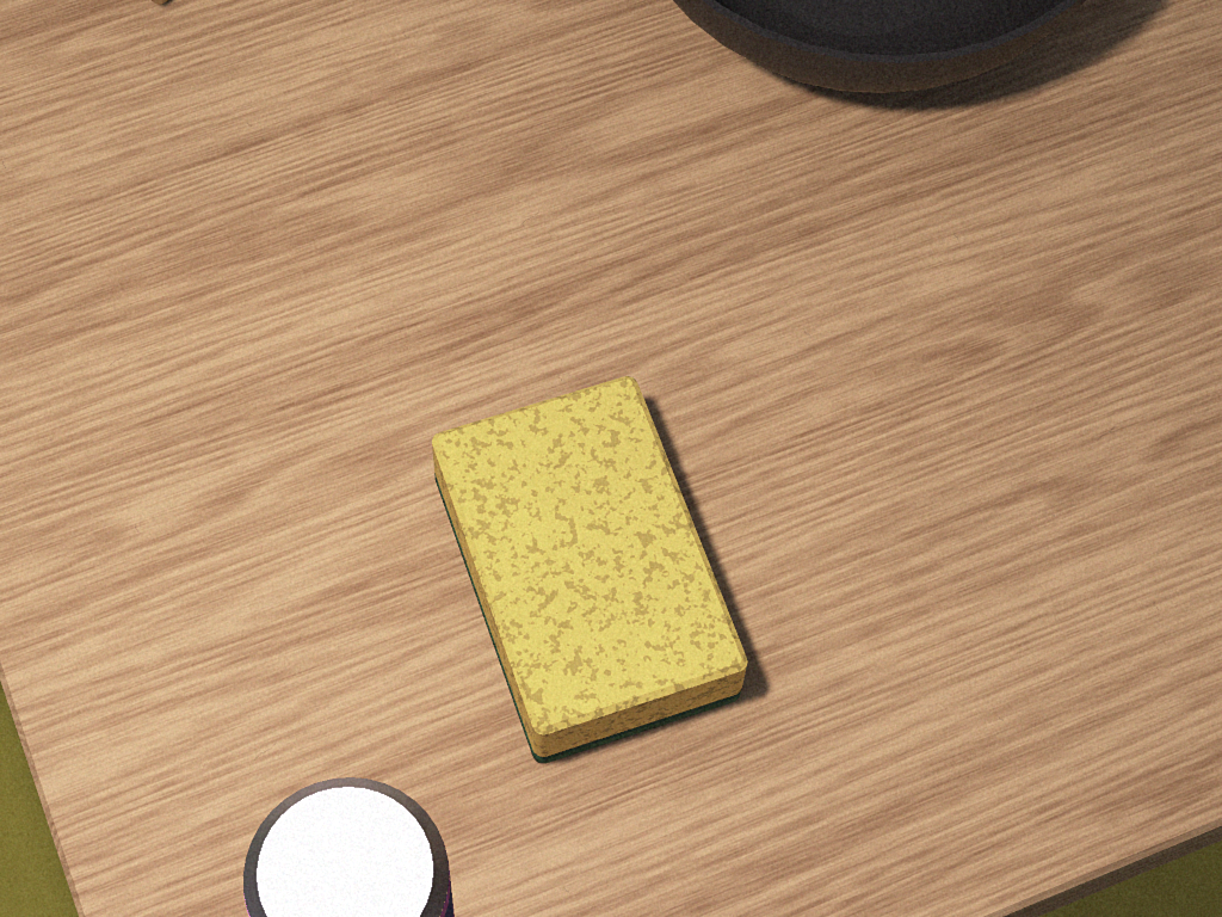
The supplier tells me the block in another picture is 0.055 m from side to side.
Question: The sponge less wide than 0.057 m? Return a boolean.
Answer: False

